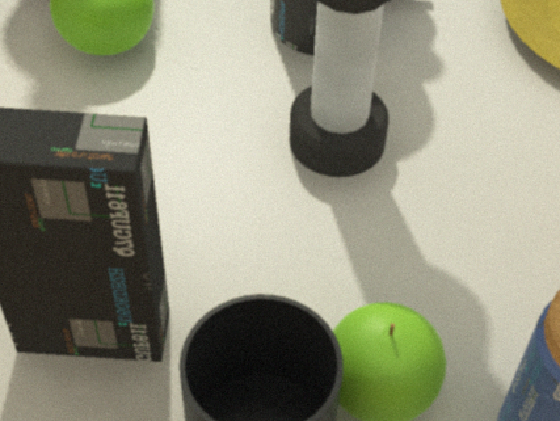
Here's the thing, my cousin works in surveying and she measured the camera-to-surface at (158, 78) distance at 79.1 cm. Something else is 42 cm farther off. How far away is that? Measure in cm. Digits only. 121.1
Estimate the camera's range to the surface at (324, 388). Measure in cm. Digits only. 59.3
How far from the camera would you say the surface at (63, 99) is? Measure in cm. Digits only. 77.5
